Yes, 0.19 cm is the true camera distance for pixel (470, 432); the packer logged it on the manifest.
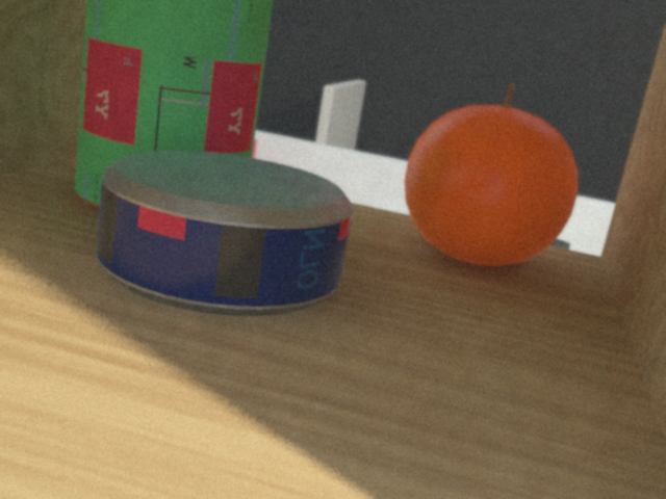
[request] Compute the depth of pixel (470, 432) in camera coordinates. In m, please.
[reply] I think there's been a mix-up: it looks like 0.189 m, not 0.19 cm.
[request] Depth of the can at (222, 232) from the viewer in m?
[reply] around 0.221 m
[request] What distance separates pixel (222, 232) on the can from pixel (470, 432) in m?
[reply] around 0.09 m
